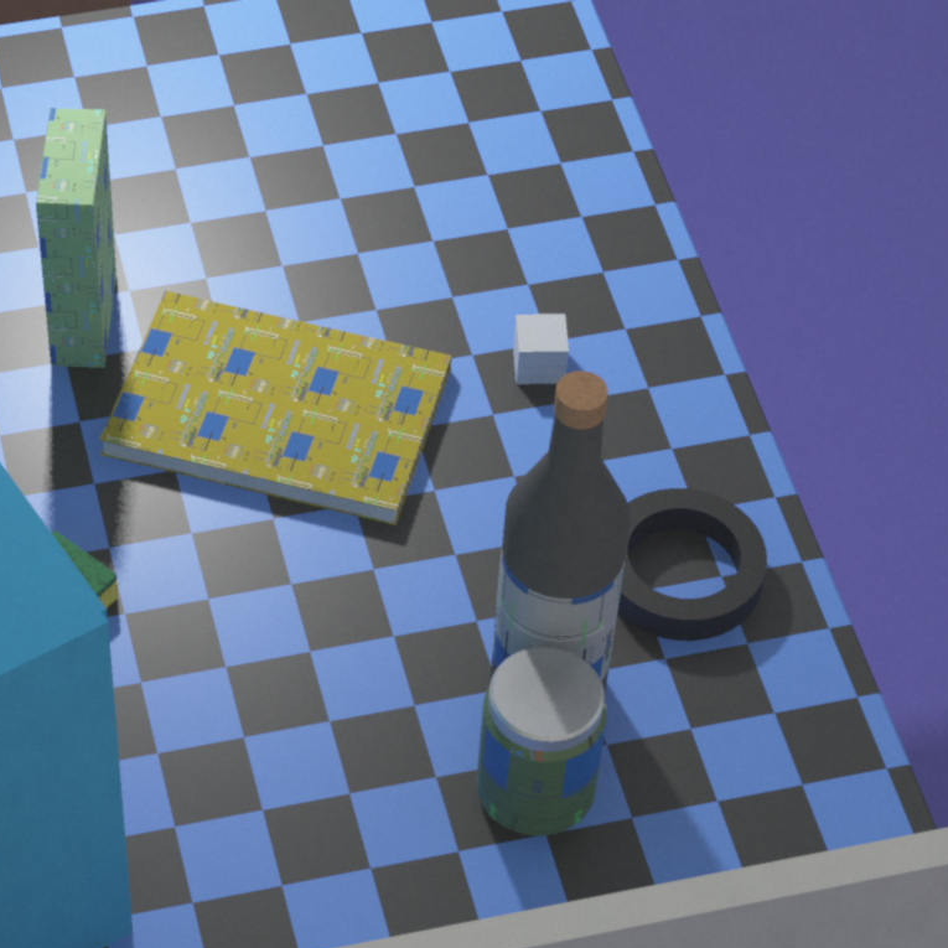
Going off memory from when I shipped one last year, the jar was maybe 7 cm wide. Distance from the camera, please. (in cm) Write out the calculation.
Physical size: about 7.4 cm
Edges: (481, 732), (602, 749)
Size in the image = sqrt((602 - 481)^2 + (749 - 732)^2) = 122 px
Focal length: about 3030 px
Depth = focal length * physical size / size in the image = 3030 * 7.4 / 122 = 183.8 cm
